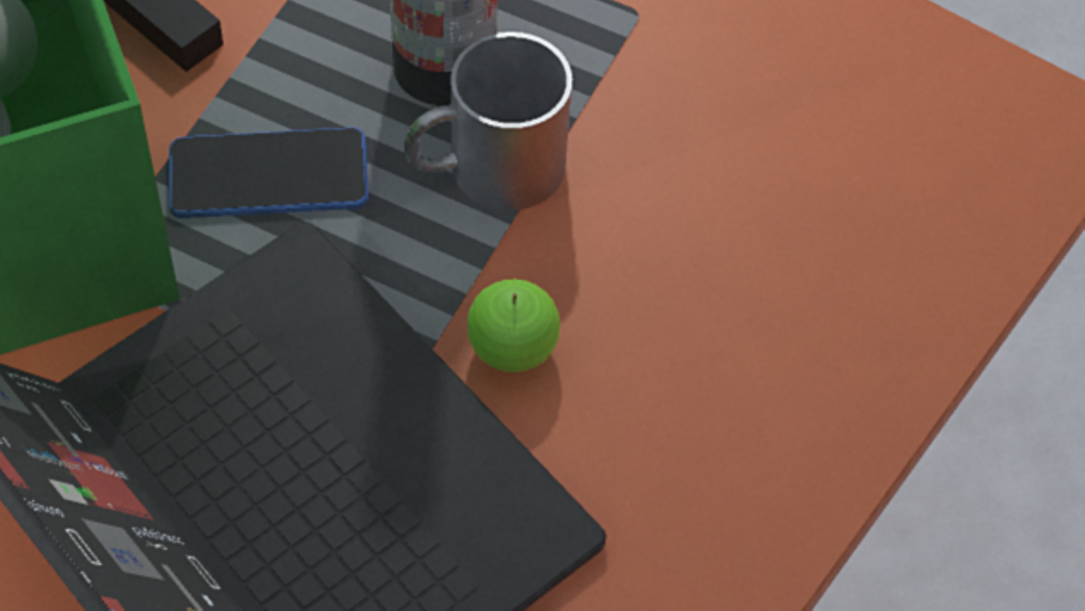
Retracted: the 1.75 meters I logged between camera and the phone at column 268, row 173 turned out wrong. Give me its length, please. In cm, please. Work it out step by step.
Depth: about 149.7 cm
Edges: (169, 178), (365, 167)
Size in pixels = sqrt((365 - 169)^2 + (178 - 167)^2) = 196 px
Focal length: about 2110 px
Actual size = depth * size in pixels / focal length = 149.7 * 196 / 2110 = 13.9 cm
